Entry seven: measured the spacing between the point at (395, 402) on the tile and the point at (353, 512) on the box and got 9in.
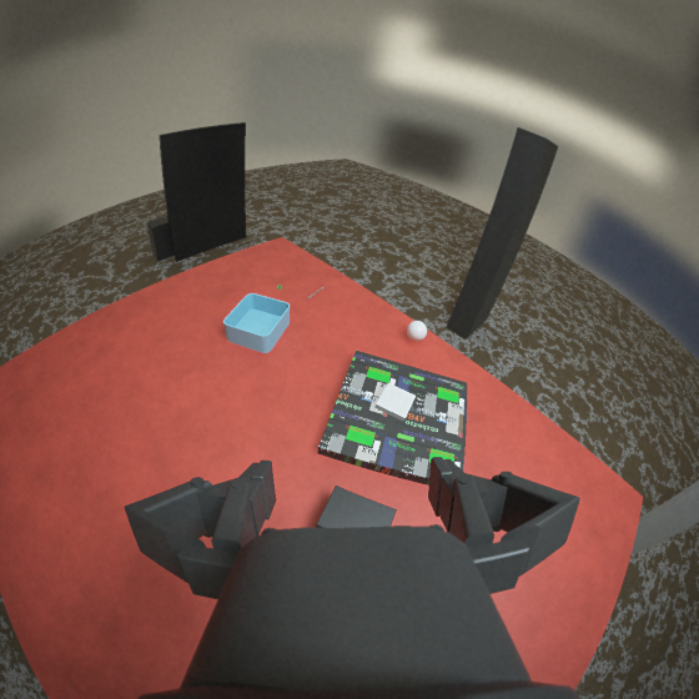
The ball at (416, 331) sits 29.2in from the camera.
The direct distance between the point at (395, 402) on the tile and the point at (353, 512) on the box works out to 9in.
